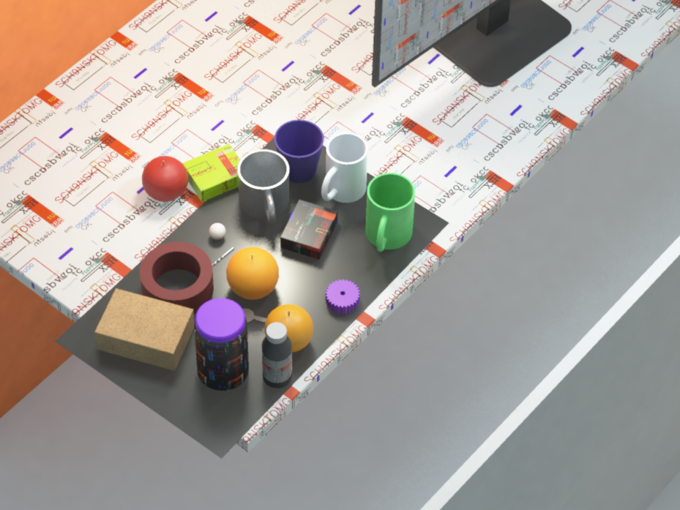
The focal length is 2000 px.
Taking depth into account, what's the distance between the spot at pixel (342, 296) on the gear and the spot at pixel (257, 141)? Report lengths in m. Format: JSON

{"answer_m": 0.36}

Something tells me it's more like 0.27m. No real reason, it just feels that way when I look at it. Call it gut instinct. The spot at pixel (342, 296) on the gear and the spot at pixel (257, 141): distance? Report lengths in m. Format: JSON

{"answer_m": 0.36}

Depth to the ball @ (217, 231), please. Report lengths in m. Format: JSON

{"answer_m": 3.2}

